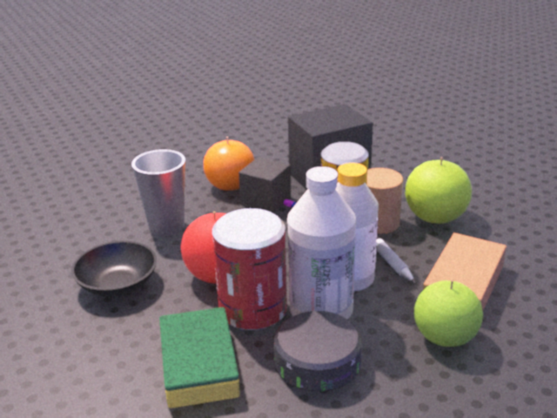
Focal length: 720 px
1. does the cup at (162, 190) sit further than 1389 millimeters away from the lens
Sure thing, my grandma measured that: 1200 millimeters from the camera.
no
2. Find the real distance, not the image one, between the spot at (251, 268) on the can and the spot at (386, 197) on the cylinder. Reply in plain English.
The segment joining the spot at (251, 268) on the can and the spot at (386, 197) on the cylinder has a length of 337 millimeters.
